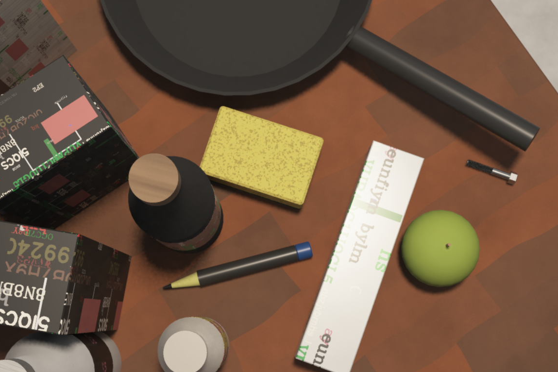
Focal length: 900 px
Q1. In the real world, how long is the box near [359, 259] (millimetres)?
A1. 187 millimetres end to end.

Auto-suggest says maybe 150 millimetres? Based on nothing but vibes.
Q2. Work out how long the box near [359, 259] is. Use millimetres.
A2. around 187 millimetres

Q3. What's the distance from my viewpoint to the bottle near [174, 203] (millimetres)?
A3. About 569 millimetres from the camera.

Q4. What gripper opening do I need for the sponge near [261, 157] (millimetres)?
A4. Roughly 61 millimetres.

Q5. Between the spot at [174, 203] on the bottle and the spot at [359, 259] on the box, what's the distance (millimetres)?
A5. approx 208 millimetres

